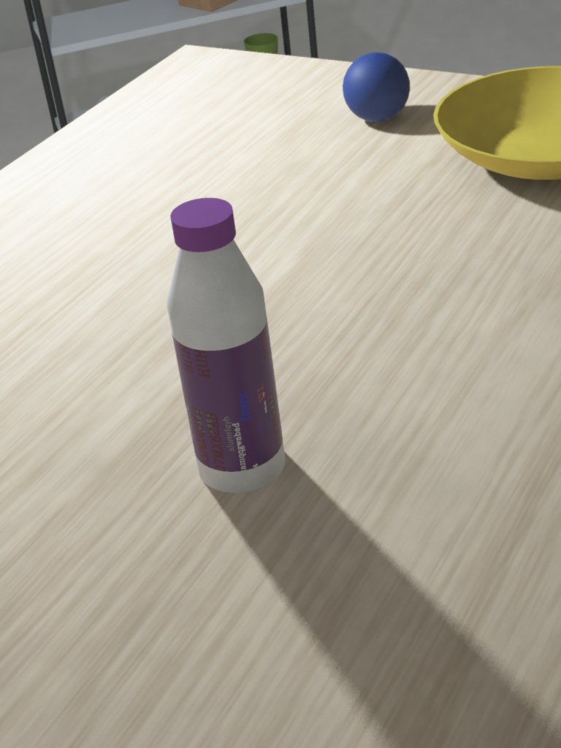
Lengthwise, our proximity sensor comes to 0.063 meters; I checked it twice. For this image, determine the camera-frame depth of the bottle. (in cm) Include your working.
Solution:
Real size ≈ 4.8 cm
Edge pixels: (175, 352), (269, 337)
Apparent size = √((269 − 175)² + (352 − 337)²) = 95 px
Focal length ≈ 1170 px
Depth = focal length × real size ÷ apparent size = 1170 × 4.8 ÷ 95 = 59.1 cm
